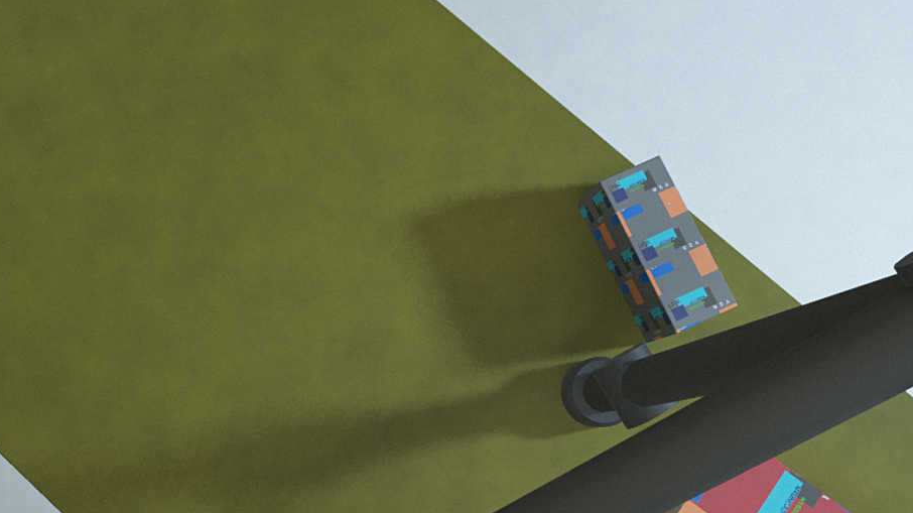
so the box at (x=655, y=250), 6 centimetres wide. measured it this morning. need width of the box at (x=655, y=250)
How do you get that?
Physical span = 6.0 cm (as stated)
Answer: 6.0 cm
